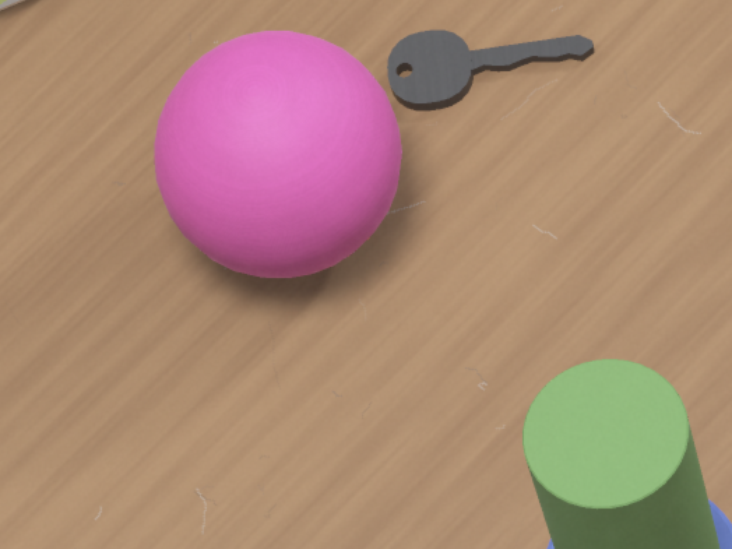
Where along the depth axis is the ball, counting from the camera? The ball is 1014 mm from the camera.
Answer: Using the given value, 1014 mm.
